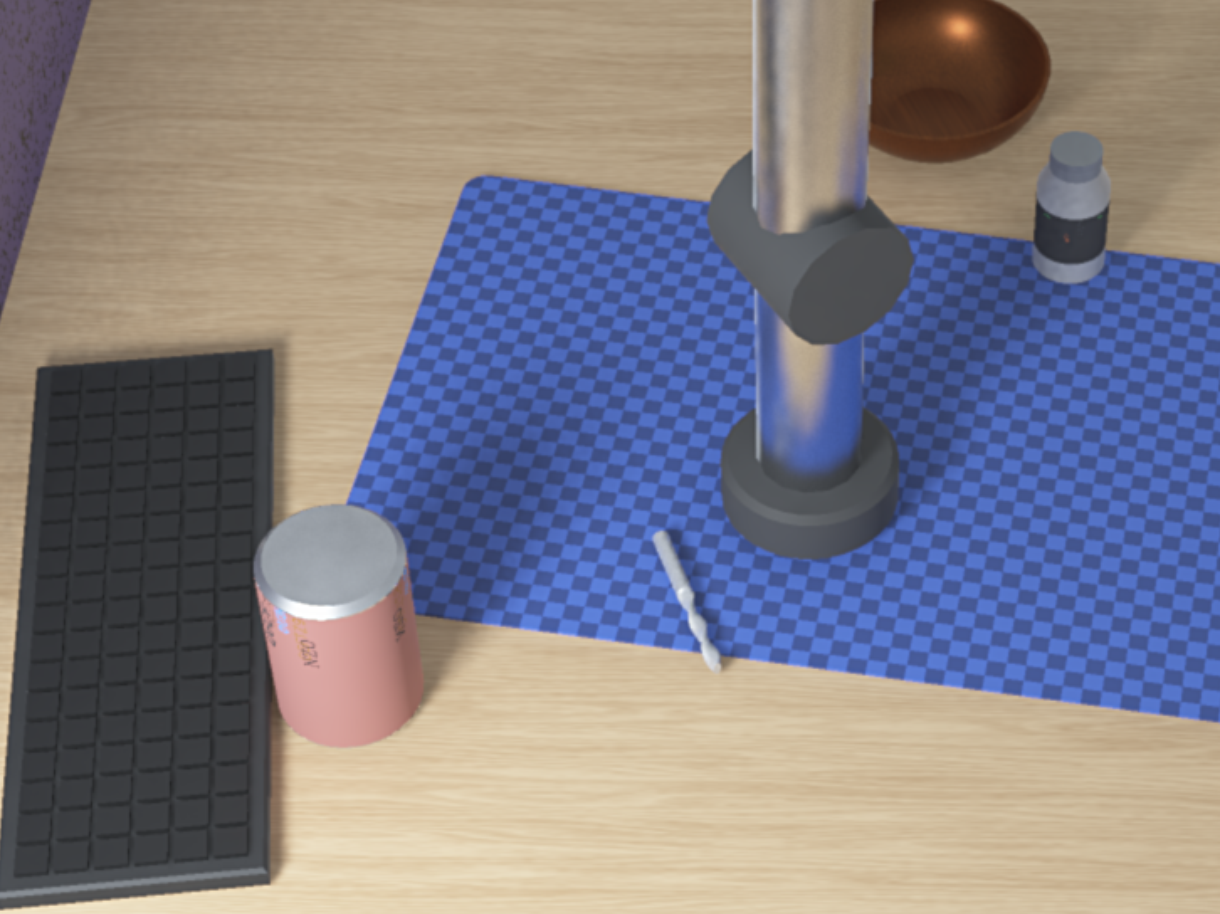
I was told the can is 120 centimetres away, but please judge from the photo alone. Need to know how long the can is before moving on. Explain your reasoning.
Distance from the camera ≈ 160.8 cm
Endpoints: (320, 505), (360, 746)
Apparent span = √((360 − 320)² + (746 − 505)²) = 244 px
Focal length ≈ 3230 px
Real span = distance from the camera × apparent span / focal length = 160.8 × 244 / 3230 = 12.1 cm
